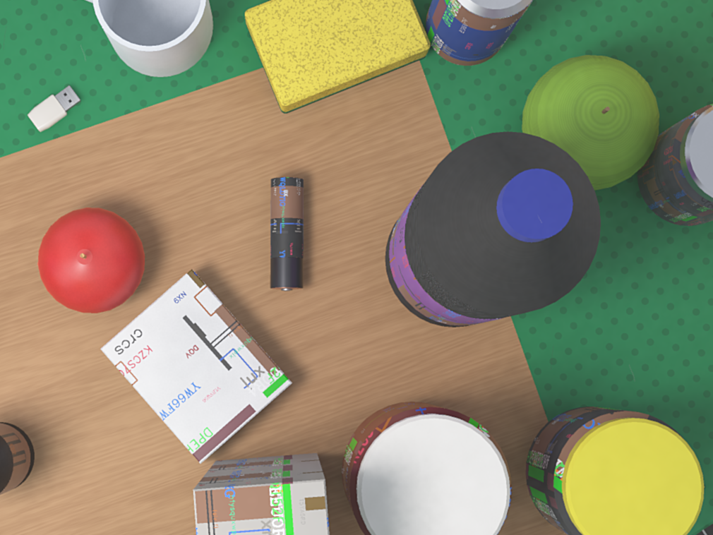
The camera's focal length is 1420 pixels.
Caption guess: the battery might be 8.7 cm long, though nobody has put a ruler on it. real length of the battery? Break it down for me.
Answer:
Distance from the camera ≈ 89.4 cm
Edge pixels: (286, 177), (286, 290)
Apparent size = 290 - 177 = 113 px
Actual size = distance from the camera · apparent size / focal length = 89.4 · 113 / 1420 = 7.1 cm
